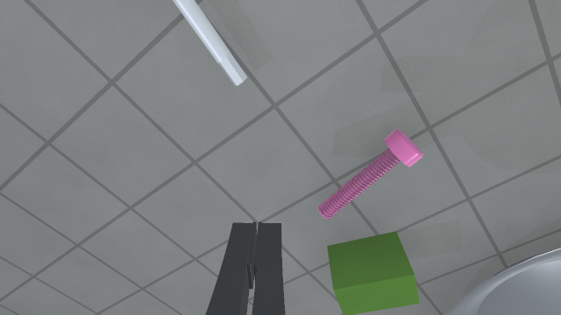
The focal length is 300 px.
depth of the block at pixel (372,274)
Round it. 14 centimeters
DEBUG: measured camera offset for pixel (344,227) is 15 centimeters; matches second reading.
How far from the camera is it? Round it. 15 centimeters
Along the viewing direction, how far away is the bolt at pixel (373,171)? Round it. 12 centimeters
